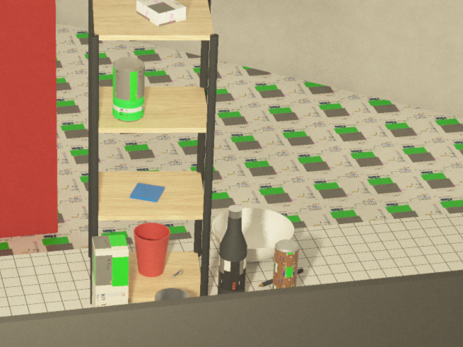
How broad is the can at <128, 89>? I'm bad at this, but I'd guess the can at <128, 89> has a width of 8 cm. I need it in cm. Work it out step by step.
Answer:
Distance ≈ 368.0 cm
Edges: (112, 89), (143, 89)
Size in pixels = 143 - 112 = 31 px
Focal length ≈ 1780 px
Physical size = distance × size in pixels / focal length = 368.0 × 31 / 1780 = 6.4 cm
